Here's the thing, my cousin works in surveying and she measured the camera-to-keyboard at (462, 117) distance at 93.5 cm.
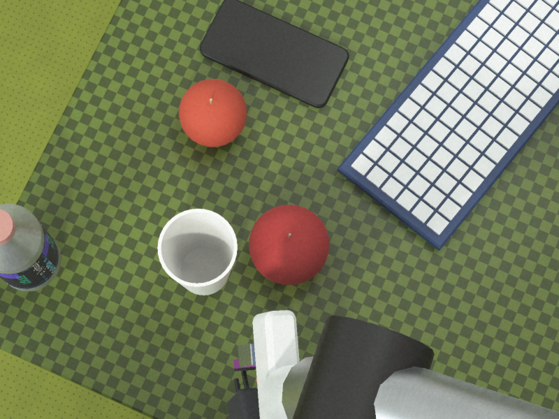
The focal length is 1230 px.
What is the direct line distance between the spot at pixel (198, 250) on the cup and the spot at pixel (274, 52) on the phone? 16.6 cm
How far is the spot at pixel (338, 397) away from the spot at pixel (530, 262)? 32 cm
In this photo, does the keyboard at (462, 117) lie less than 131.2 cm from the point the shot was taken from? yep
